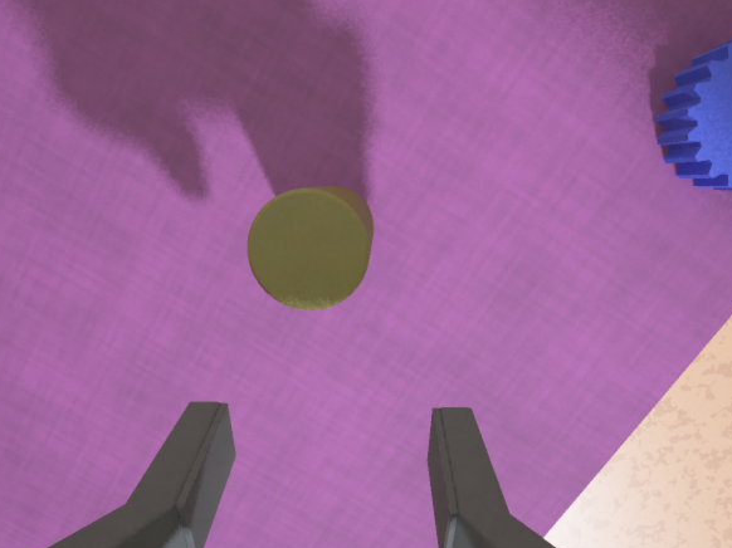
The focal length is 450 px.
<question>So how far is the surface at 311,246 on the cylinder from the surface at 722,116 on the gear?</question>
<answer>15.2 centimeters</answer>
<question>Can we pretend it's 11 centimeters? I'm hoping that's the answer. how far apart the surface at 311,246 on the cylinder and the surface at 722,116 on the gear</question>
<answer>15.2 centimeters</answer>
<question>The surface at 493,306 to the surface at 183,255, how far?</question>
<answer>13.6 centimeters</answer>
